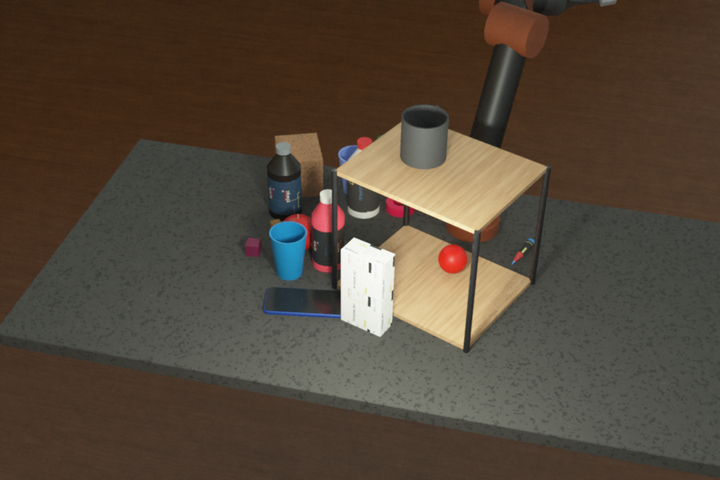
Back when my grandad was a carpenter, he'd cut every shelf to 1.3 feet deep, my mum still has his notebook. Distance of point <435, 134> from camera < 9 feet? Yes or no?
Yes

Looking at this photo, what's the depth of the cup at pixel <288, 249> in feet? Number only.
6.8

